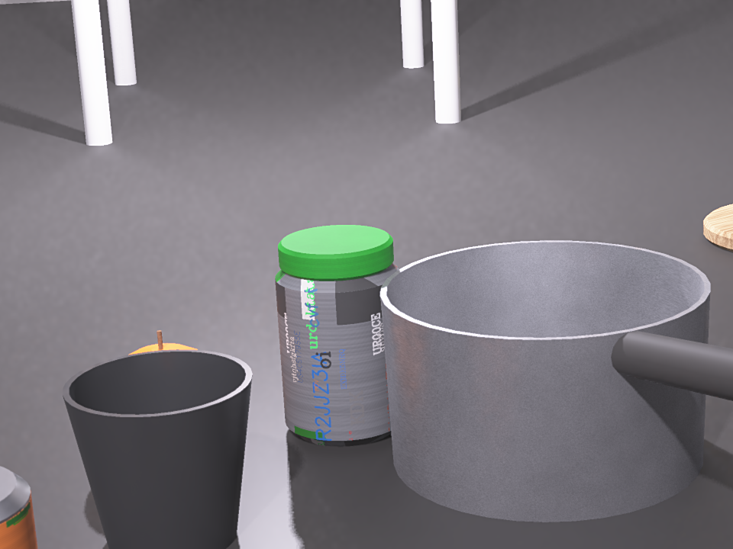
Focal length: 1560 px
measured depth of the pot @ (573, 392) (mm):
734
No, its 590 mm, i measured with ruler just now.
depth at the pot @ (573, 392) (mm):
590
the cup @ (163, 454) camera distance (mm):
567
